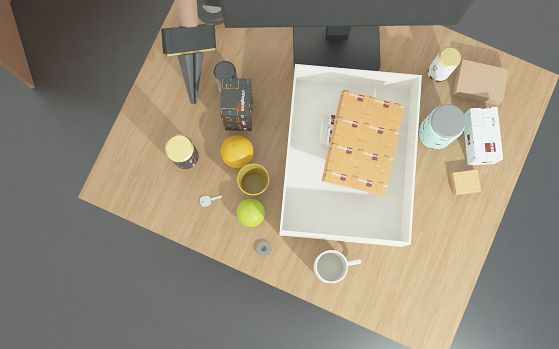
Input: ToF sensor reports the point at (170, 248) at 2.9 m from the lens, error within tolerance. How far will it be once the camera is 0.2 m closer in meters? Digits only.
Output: 2.7
